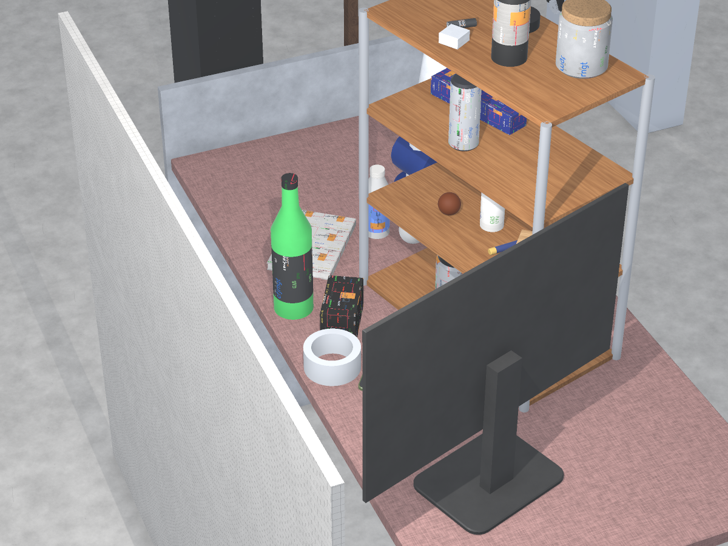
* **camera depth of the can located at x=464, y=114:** 2.9m
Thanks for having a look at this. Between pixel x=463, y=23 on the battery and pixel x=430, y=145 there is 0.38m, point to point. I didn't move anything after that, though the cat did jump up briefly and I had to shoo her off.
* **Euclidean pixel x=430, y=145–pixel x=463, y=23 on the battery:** 0.38m
